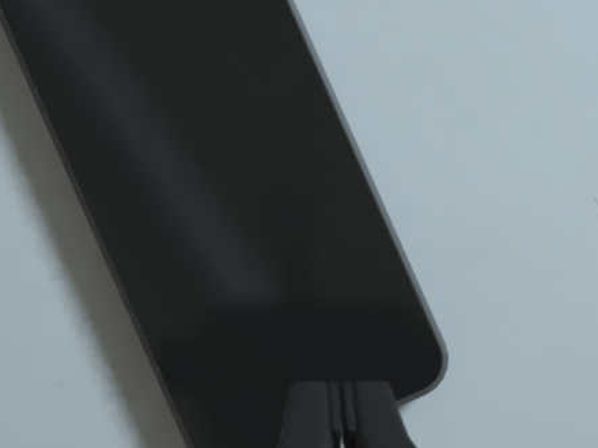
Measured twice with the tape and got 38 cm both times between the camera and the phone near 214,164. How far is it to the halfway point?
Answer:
That comes to 19 cm.
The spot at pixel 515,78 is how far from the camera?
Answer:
39.2 cm from the camera.
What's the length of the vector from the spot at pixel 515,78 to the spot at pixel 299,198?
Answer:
9.8 cm
